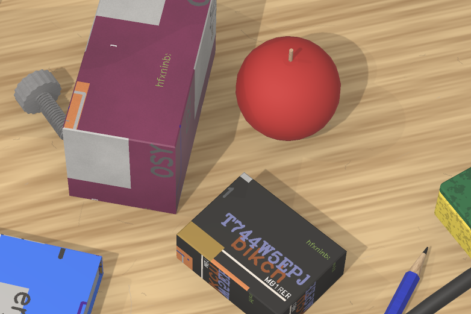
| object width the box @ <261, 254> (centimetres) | 8.7 |
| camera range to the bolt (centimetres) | 113.9 |
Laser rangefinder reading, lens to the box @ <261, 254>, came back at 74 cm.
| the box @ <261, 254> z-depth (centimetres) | 74 |
